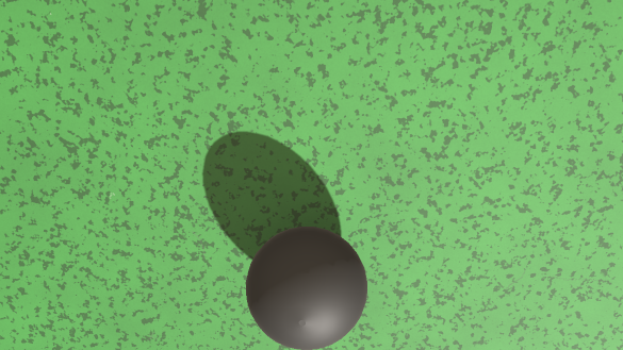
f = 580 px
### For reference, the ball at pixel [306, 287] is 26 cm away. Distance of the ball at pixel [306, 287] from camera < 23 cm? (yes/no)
no

